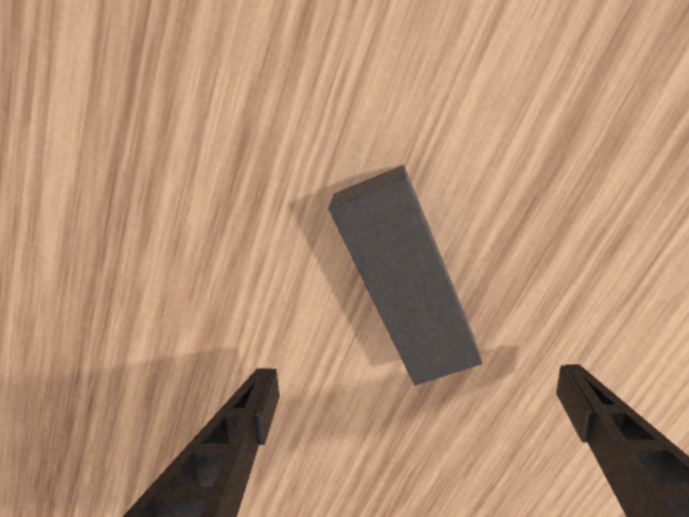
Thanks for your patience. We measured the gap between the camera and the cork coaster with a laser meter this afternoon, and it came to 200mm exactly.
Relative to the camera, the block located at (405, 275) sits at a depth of 135mm.
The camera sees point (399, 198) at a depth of 125mm.
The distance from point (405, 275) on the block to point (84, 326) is 120mm.
